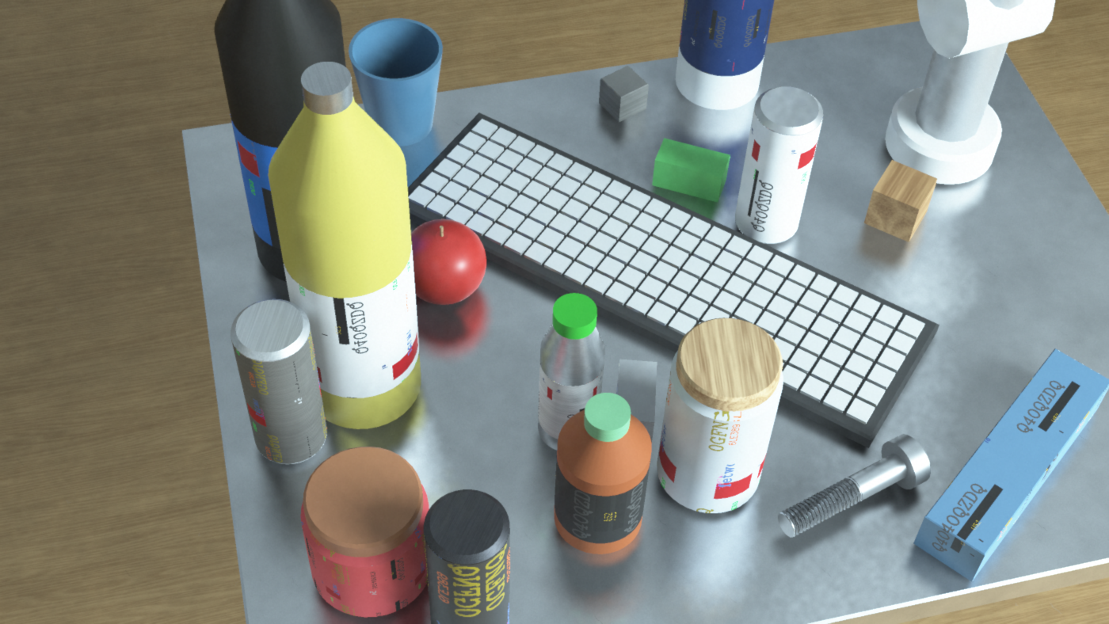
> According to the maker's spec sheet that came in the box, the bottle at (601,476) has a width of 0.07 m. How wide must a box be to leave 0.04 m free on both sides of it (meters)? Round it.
0.15
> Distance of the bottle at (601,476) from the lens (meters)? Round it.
1.14
